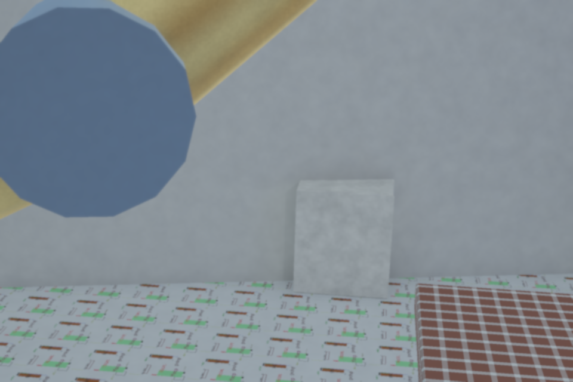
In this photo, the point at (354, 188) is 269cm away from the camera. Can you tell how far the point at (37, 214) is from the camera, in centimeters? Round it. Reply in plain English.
269cm from the camera.
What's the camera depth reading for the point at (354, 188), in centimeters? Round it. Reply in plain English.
Using the given value, 269cm.
